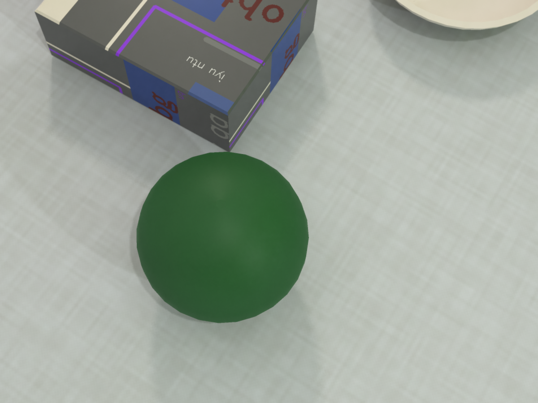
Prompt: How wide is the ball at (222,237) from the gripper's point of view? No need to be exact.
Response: 5 centimetres.

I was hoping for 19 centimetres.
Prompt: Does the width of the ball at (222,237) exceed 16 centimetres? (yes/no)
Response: No.

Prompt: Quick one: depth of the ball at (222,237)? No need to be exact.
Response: 24 centimetres.

